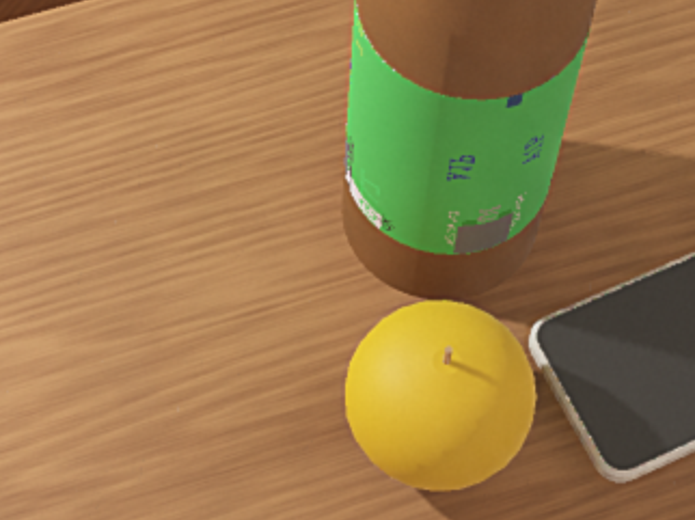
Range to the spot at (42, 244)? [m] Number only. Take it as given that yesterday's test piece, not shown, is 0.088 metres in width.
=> 0.788
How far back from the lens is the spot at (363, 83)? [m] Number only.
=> 0.682
